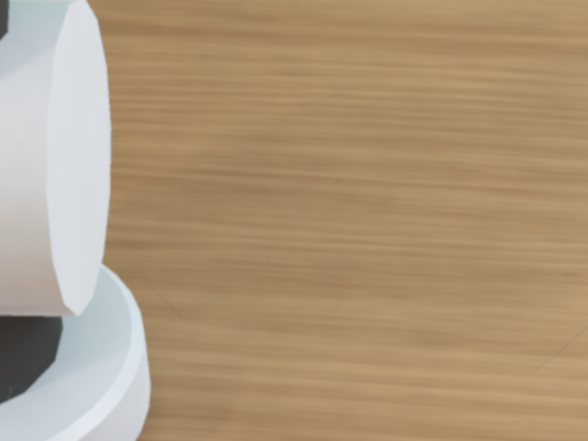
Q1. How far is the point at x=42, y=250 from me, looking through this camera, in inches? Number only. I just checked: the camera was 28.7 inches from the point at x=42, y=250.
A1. 28.7

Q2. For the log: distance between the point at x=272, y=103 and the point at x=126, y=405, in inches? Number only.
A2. 10.9

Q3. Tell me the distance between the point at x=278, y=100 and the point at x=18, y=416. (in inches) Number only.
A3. 12.2

